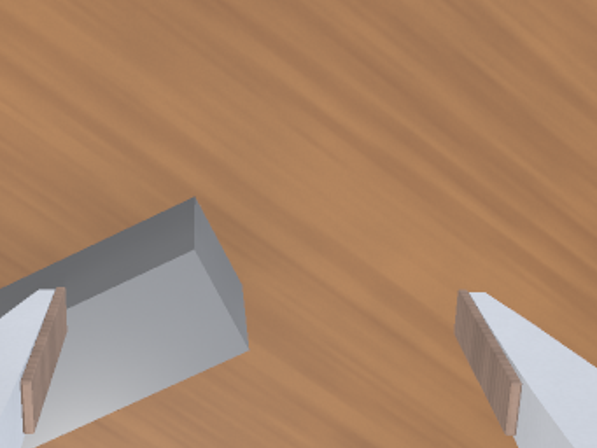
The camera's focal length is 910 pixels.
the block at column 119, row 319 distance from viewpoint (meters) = 0.23
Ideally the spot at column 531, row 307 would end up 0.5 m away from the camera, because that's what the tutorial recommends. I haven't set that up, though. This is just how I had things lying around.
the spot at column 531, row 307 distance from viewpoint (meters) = 0.29
